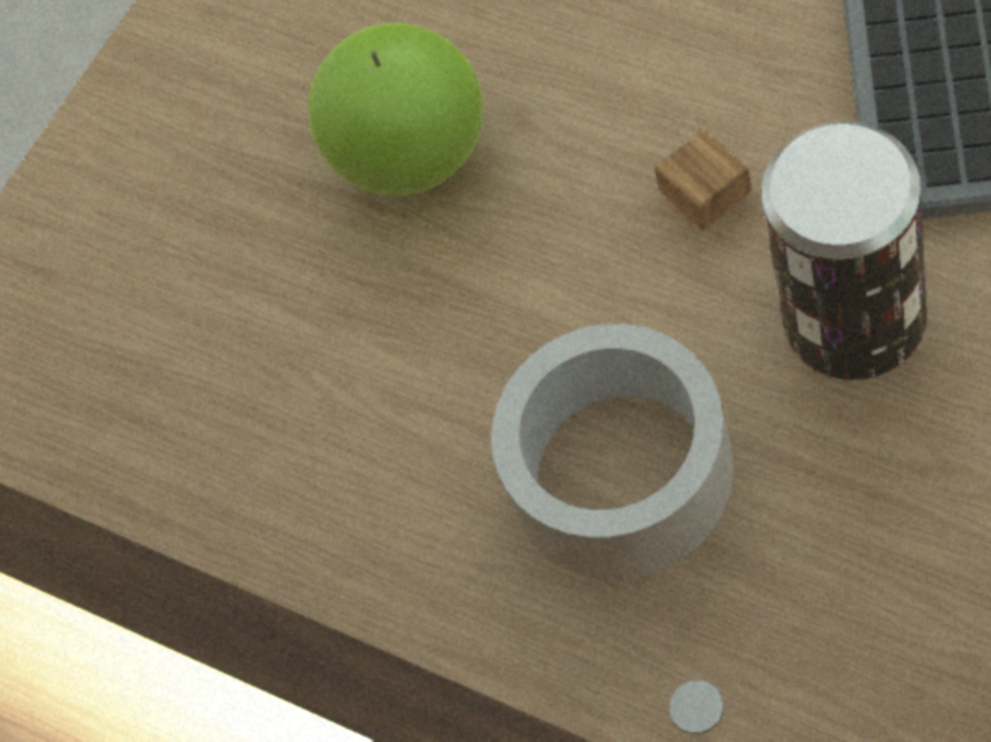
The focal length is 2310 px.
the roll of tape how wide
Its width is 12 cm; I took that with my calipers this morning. 12 cm.
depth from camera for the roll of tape Around 126.5 cm.
